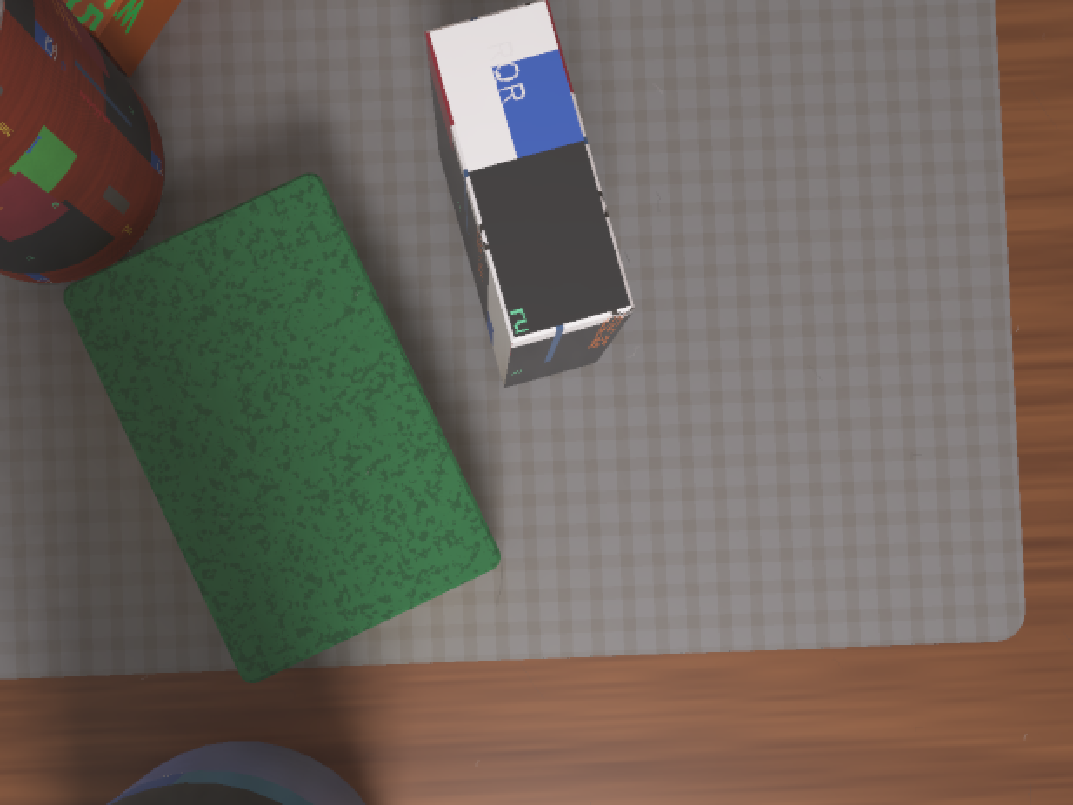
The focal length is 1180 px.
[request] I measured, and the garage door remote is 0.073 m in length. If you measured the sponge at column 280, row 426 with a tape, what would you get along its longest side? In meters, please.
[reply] Roughly 0.111 m
